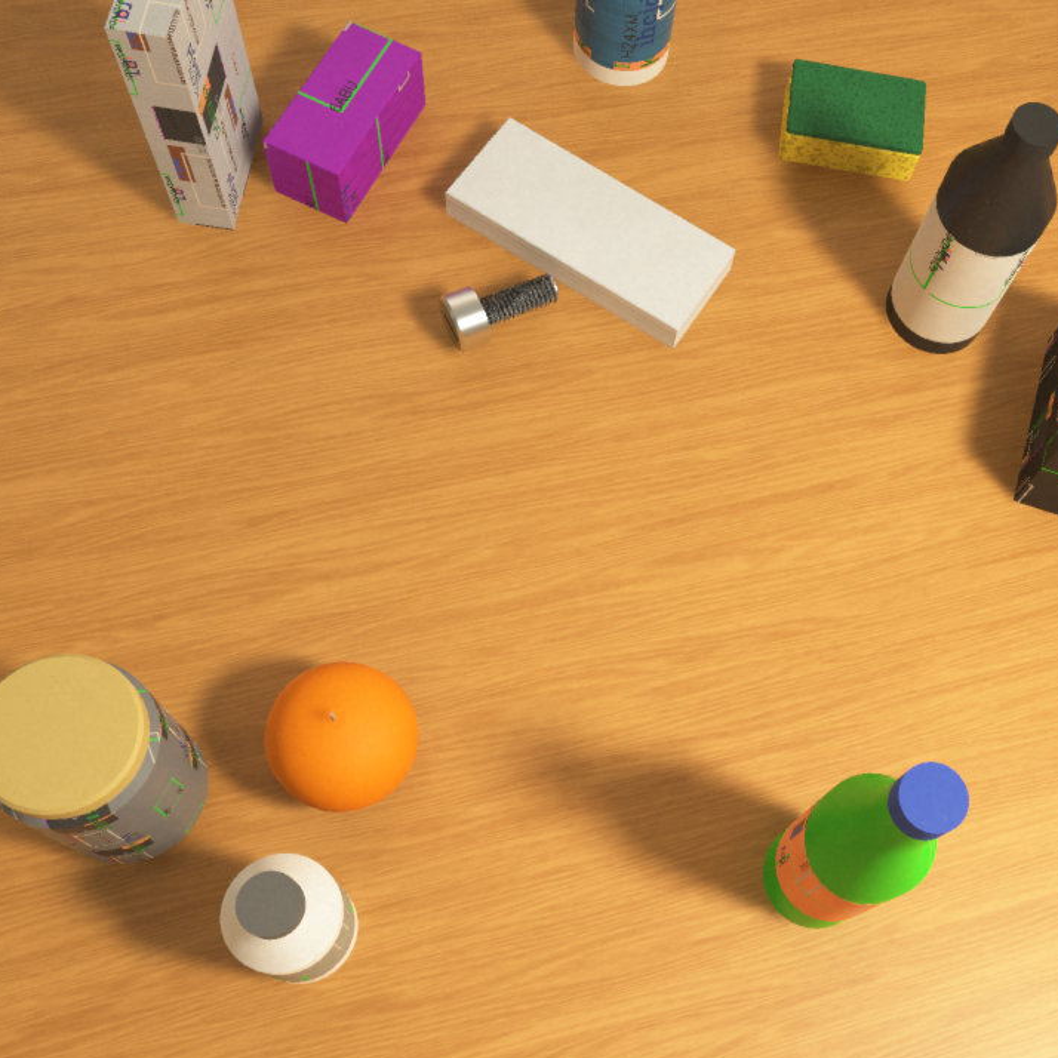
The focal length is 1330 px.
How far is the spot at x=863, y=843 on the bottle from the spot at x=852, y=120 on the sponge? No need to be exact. Roughly 21in
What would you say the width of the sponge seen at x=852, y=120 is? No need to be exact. Roughly 4in
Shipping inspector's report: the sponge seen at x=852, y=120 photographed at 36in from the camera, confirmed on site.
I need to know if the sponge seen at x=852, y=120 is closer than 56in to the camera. Yes
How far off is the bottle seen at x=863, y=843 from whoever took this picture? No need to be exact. Roughly 24in
